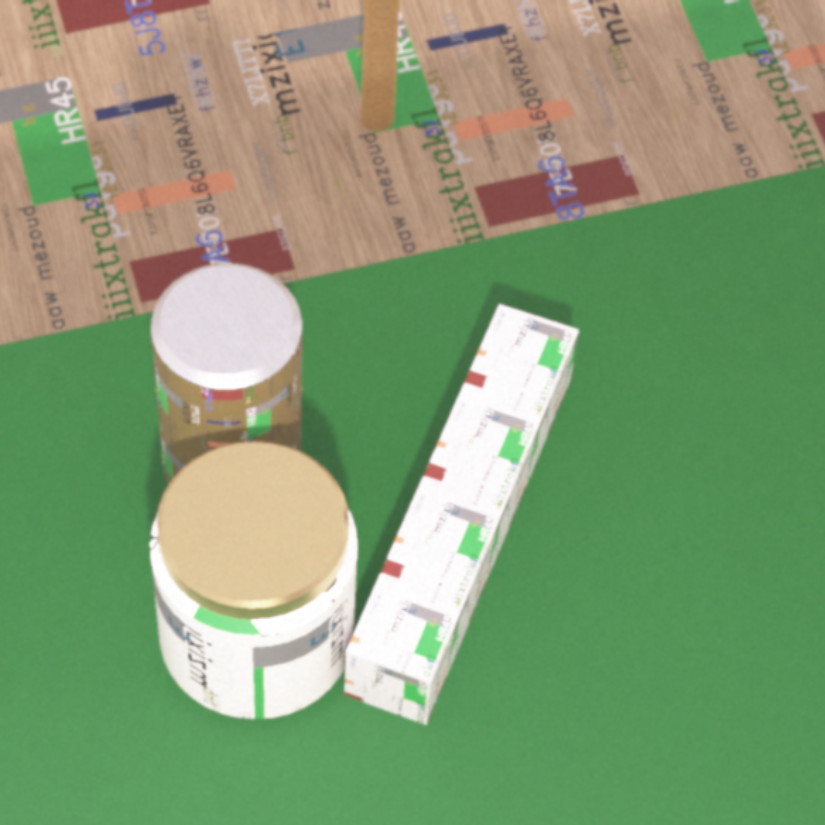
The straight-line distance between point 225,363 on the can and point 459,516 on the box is 13.3 cm.
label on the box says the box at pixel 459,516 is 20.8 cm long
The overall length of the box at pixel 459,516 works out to 20.8 cm.
